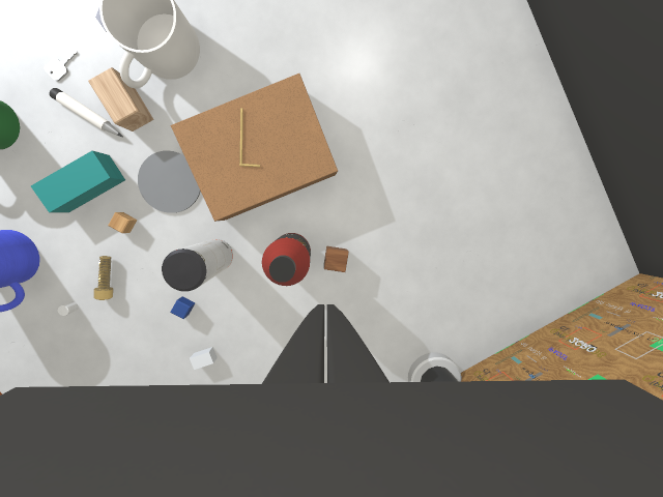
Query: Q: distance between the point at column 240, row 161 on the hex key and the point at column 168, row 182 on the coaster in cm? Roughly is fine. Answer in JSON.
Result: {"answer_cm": 14}
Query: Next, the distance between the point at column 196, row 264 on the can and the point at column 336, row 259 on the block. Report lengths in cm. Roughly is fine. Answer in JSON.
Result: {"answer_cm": 20}
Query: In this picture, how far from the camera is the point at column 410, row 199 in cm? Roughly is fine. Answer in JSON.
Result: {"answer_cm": 51}
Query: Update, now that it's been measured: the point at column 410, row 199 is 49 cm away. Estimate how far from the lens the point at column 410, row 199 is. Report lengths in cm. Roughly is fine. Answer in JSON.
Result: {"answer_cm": 49}
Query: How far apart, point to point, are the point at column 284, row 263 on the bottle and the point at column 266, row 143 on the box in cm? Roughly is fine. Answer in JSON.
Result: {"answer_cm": 18}
